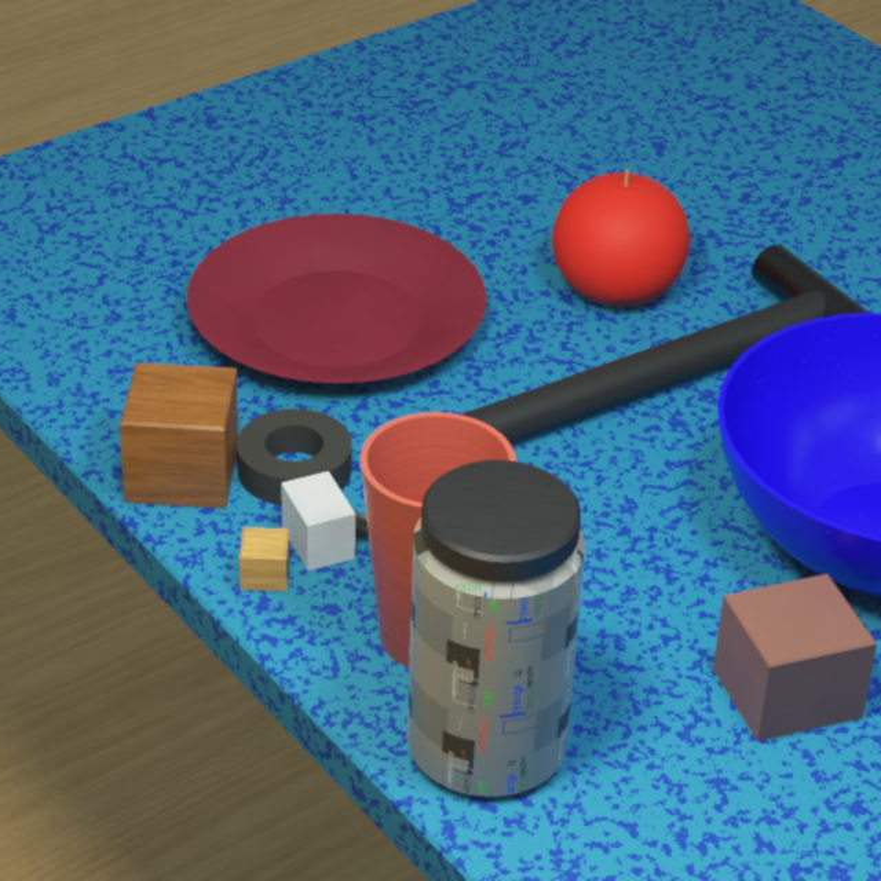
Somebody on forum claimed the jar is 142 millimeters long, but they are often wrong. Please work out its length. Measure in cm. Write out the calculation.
Distance from the camera: about 106.8 cm
Edges: (488, 794), (502, 460)
Size in the image = sqrt((502 - 488)^2 + (794 - 460)^2) = 334 px
Focal length: about 2350 px
Physical size = distance from the camera * size in the image / focal length = 106.8 * 334 / 2350 = 15.2 cm
